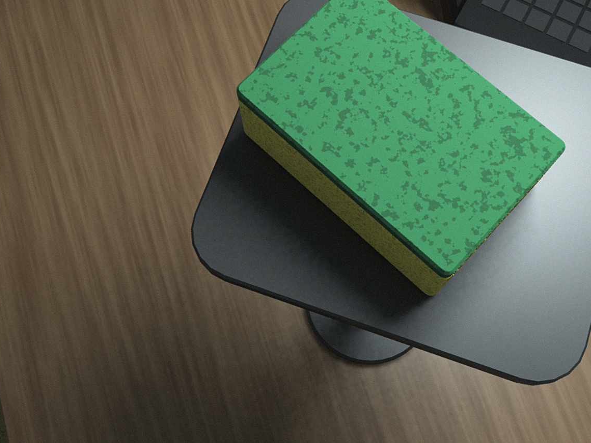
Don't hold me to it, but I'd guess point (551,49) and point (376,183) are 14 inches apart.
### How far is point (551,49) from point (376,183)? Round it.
16 inches.

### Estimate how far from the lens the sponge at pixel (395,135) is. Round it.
10 inches.

